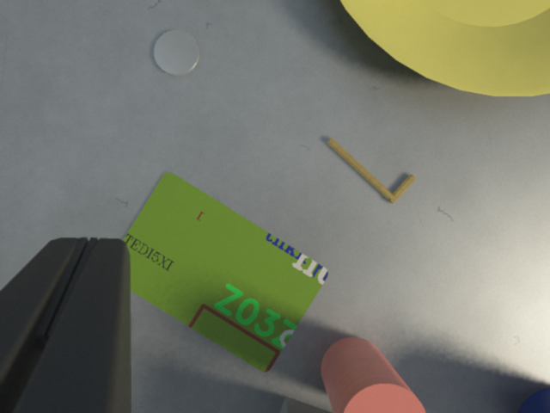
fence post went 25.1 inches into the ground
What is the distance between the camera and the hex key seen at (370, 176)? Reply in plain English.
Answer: The distance from the camera to the hex key seen at (370, 176) is 7.4 inches.
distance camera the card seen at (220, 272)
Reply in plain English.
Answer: The card seen at (220, 272) sits 7.4 inches from the camera.
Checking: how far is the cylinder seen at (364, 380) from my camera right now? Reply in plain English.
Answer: The range from the camera to the cylinder seen at (364, 380) is 5.7 inches.
